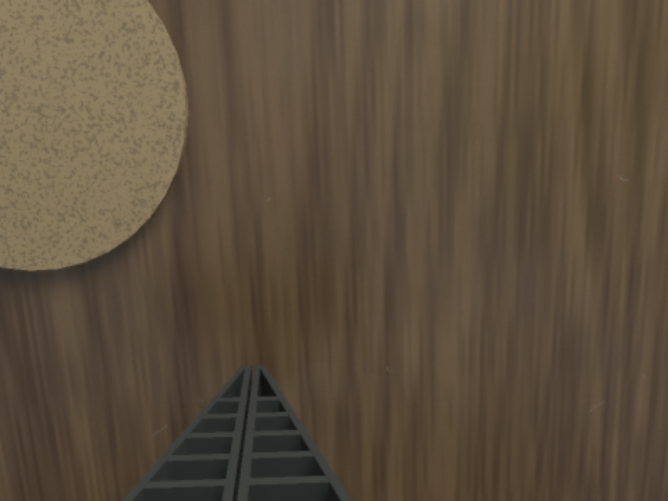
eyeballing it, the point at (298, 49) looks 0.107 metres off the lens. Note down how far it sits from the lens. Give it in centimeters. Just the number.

14.9

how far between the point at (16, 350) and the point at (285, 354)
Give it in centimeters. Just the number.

9.3

